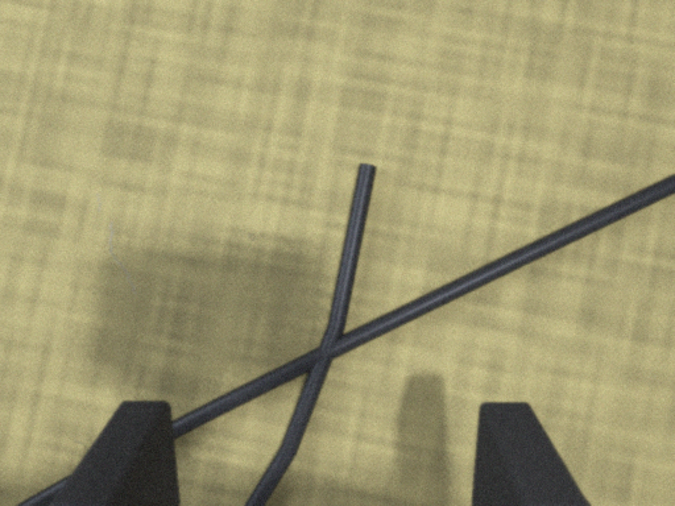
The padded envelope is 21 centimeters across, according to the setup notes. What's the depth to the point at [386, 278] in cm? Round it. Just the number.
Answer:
15
